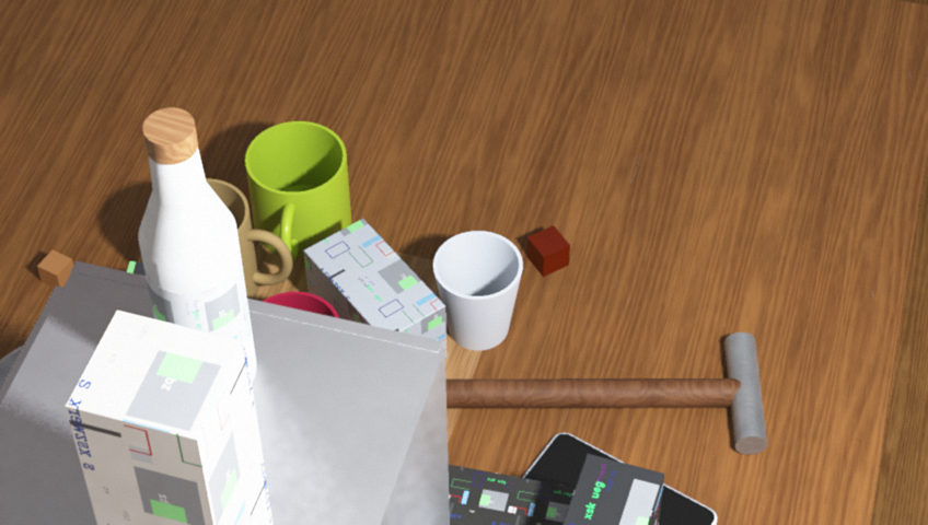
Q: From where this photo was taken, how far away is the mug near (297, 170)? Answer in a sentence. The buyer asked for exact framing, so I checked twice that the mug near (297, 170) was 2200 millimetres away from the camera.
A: The answer is 2200 millimetres.
